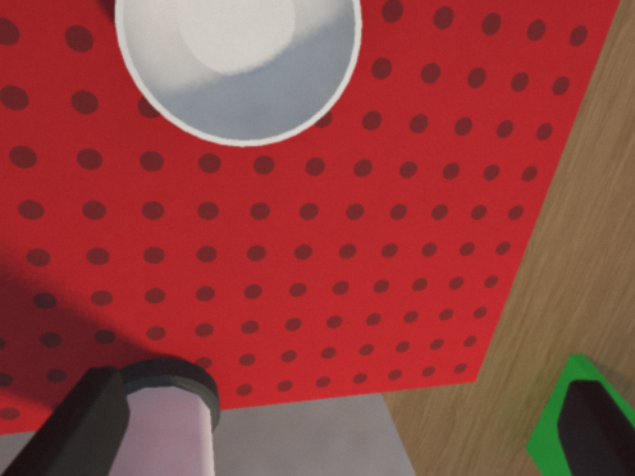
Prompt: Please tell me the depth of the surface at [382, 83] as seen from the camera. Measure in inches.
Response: Approximately 12.4 in

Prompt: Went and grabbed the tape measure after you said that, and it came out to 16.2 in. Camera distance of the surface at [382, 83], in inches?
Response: 16.2 in

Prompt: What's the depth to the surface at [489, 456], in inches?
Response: Approximately 101.5 in

